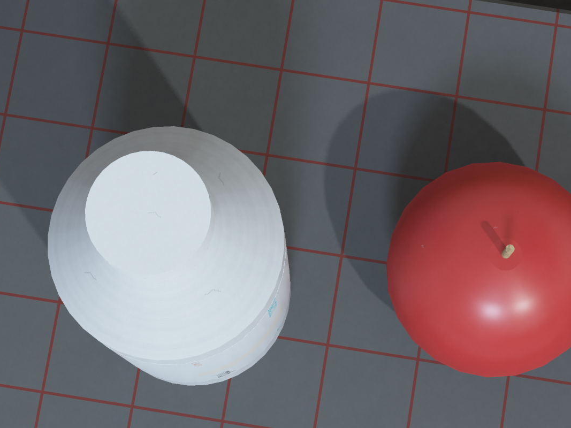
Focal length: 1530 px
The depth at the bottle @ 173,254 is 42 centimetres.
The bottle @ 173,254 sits 42 centimetres from the camera.
